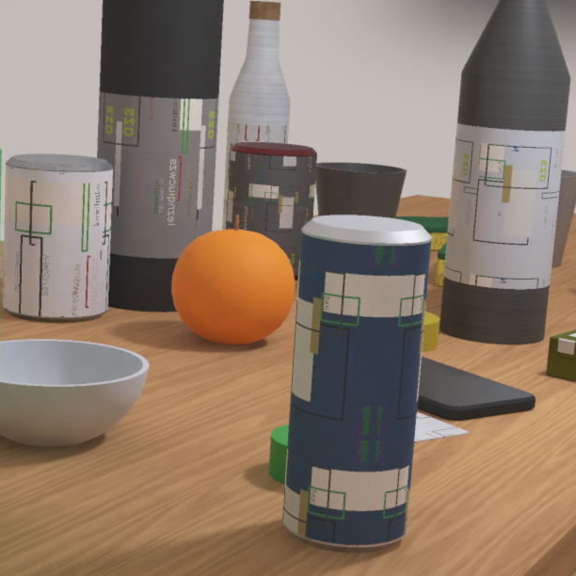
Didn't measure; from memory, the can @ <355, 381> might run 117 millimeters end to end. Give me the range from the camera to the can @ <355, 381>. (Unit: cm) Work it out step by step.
Actual size ≈ 13.8 cm
Endpoints: (340, 552), (368, 216)
Size in the image = √((368 - 340)² + (552 - 216)²) = 337 px
Focal length ≈ 1420 px
Depth = focal length × actual size / size in the image = 1420 × 13.8 / 337 = 58.1 cm
